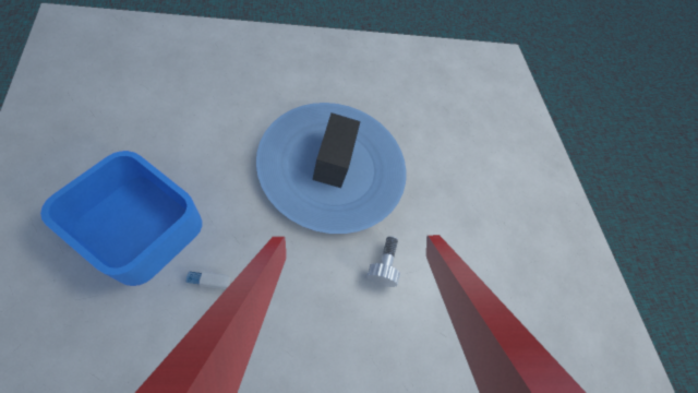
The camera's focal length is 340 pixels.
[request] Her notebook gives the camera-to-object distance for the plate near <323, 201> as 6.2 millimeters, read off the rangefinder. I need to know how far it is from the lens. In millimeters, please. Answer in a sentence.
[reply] I think there's been a mix-up: it looks like 461 millimeters, not 6.2 millimeters.
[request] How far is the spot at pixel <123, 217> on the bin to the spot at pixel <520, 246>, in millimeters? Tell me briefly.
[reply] 523 millimeters
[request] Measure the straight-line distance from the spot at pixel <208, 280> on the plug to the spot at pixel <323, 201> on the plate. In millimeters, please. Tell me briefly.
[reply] roughly 169 millimeters
